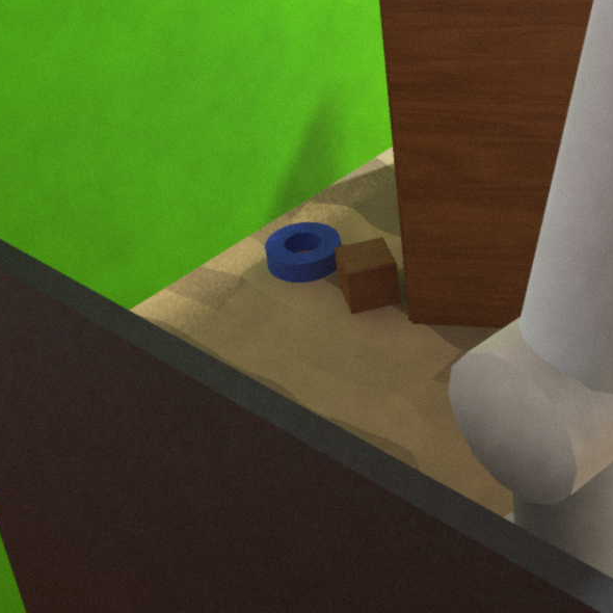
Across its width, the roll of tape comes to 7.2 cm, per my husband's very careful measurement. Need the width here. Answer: 7.2 cm
